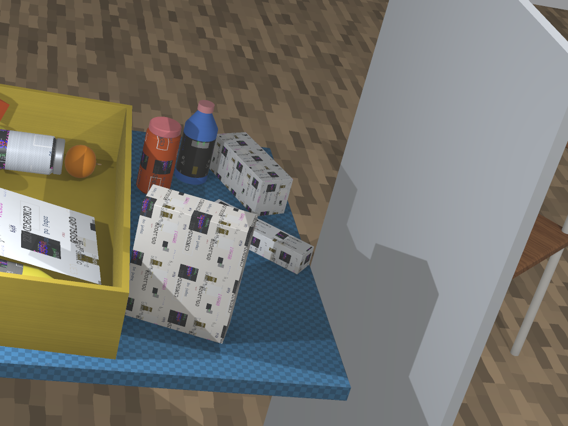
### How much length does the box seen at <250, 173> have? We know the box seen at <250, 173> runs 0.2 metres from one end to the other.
From what you told me, 0.2 metres.

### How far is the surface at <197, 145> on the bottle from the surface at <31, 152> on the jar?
It comes to 0.34 metres.

